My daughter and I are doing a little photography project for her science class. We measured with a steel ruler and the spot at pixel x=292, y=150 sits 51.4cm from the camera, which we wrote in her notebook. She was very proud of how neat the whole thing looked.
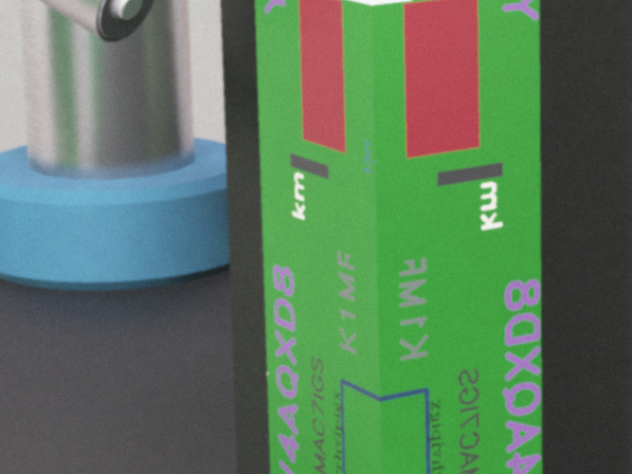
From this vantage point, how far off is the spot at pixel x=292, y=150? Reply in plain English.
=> The camera sees the spot at pixel x=292, y=150 at a depth of 51.4cm.
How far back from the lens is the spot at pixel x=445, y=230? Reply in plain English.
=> The depth of the spot at pixel x=445, y=230 is 49.7cm.
